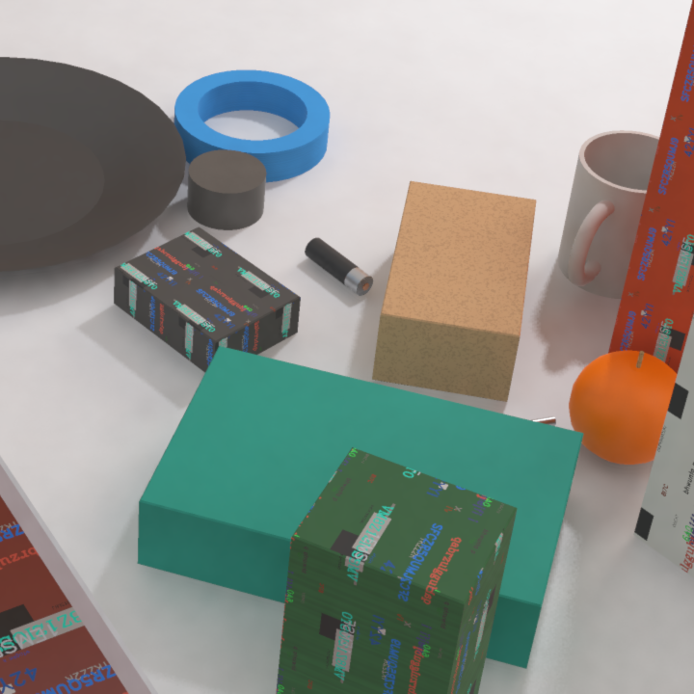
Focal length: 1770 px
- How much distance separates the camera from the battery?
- ~1.107 meters.
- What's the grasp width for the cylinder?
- ~0.049 meters.
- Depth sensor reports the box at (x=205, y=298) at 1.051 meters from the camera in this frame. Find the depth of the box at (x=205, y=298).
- 1.051 meters.
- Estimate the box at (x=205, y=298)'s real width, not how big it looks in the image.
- ~0.098 meters.
